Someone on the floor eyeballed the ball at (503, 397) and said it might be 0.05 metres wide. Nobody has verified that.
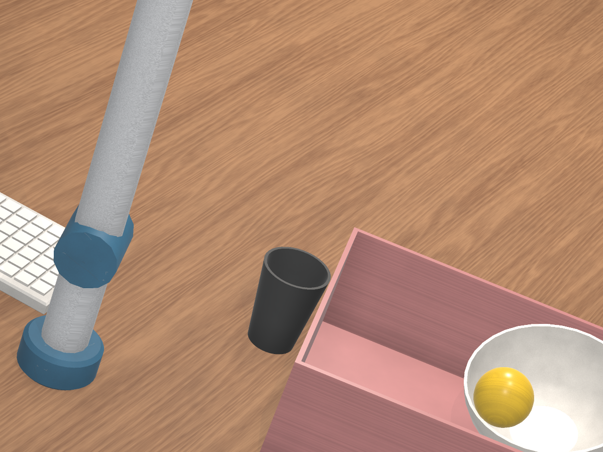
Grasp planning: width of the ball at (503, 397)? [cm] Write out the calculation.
Distance from the camera ≈ 185.6 cm
Opposite edges: (473, 397), (533, 397)
Size in the image = 533 − 473 = 60 px
Focal length ≈ 2000 px
Physical size = distance from the camera × size in the image / focal length = 185.6 × 60 / 2000 = 5.6 cm
